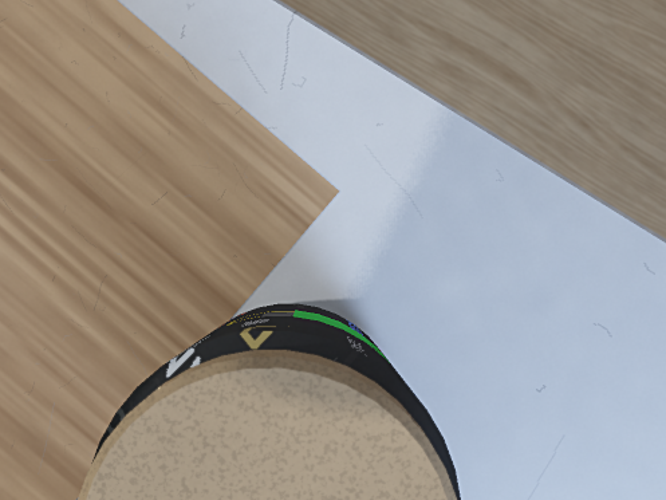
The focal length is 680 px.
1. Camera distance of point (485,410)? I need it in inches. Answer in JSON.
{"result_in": 10.6}
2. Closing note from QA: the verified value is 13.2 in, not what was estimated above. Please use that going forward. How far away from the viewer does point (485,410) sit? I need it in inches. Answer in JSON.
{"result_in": 13.2}
